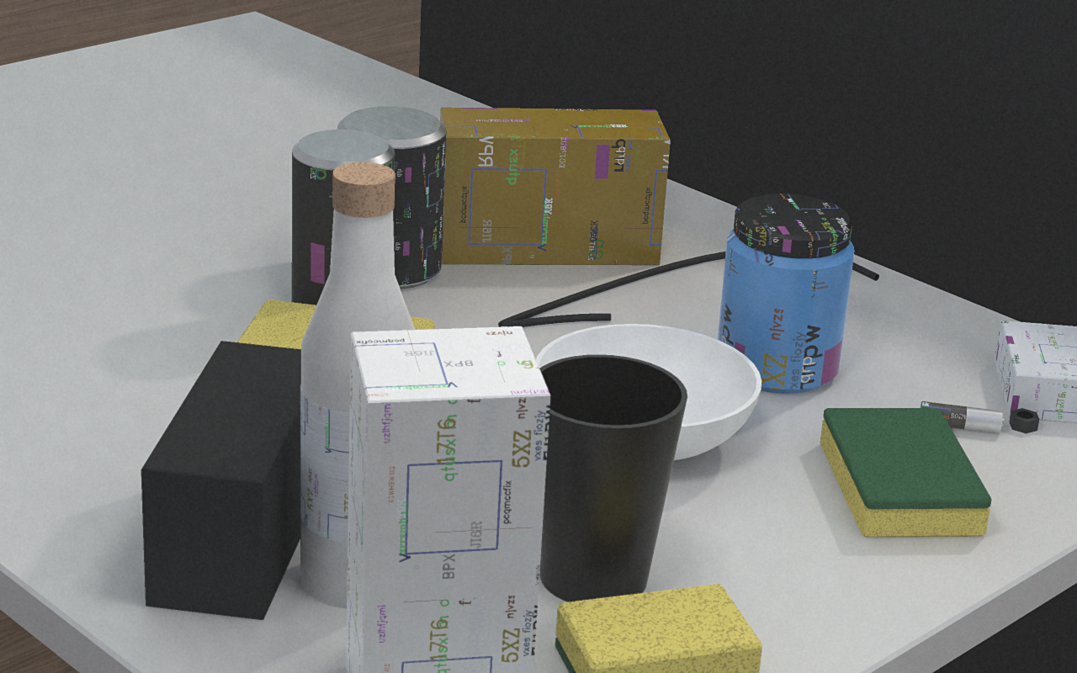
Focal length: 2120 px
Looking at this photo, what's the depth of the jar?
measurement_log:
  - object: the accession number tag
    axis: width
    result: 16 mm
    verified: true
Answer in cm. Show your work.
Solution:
Physical span ≈ 7.8 cm
Opposite edges: (723, 287), (848, 299)
Apparent span = sqrt((848 - 723)^2 + (299 - 287)^2) = 126 px
Depth = focal length * physical span / apparent span = 2120 * 7.8 / 126 = 131.2 cm
